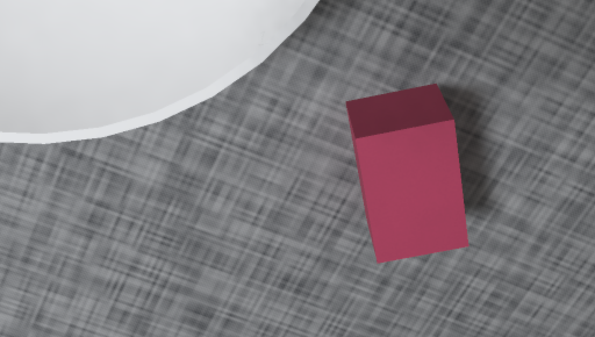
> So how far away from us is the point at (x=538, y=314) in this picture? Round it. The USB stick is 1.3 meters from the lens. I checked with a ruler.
The point at (x=538, y=314) sits about 0.34 meters away.
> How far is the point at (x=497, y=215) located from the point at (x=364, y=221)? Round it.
Around 0.05 meters.
